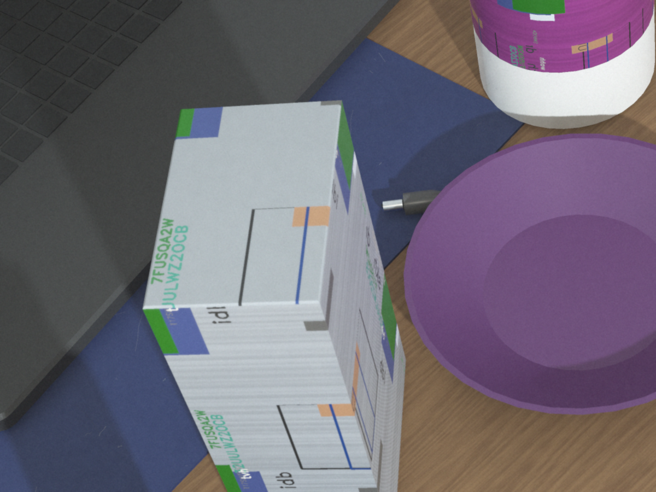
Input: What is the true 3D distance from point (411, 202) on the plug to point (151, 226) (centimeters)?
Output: 12.7 cm
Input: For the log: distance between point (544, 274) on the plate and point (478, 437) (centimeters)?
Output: 8.7 cm
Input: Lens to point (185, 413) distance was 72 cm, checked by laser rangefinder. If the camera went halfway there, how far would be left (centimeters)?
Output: 36 cm
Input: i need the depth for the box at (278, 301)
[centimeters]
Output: 52.5 cm
